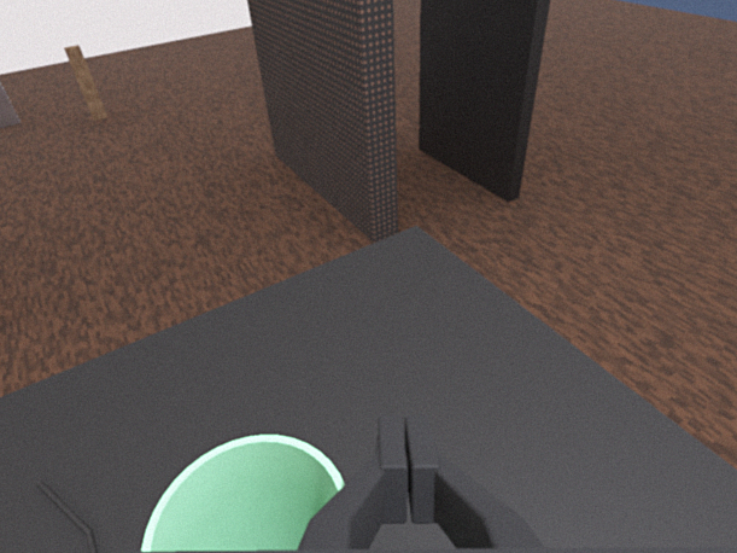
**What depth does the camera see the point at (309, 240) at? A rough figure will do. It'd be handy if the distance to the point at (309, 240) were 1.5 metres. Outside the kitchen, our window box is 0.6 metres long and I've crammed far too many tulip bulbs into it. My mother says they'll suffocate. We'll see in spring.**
approx. 1.8 metres

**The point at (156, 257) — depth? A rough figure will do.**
approx. 1.8 metres

